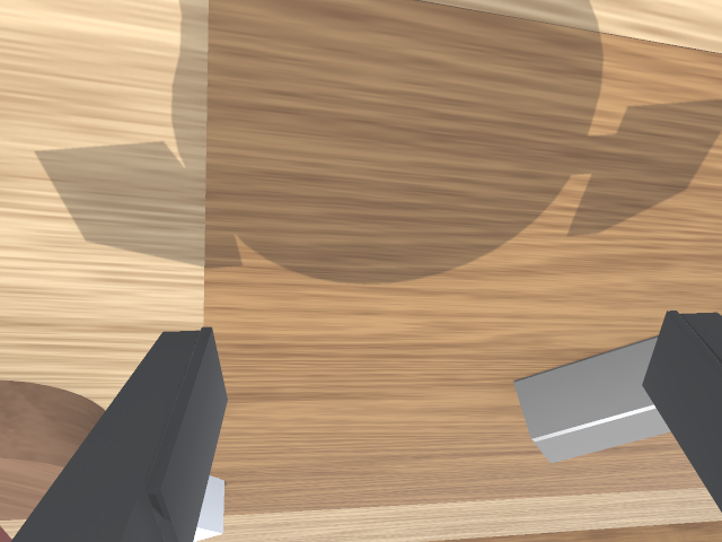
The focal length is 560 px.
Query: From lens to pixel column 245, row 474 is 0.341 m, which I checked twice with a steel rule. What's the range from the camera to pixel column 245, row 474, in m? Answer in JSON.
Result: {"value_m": 0.341}
